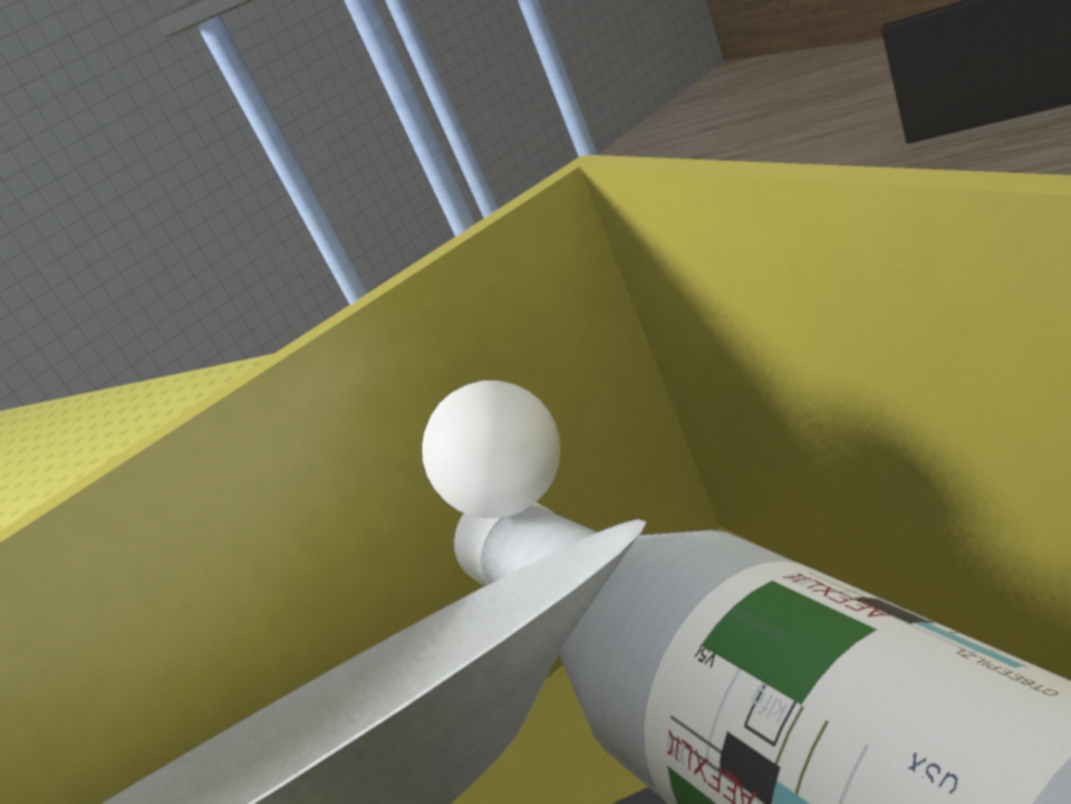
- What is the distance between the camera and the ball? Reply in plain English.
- Approximately 0.271 meters.
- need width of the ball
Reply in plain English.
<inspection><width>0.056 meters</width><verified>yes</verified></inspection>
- 0.056 meters wide.
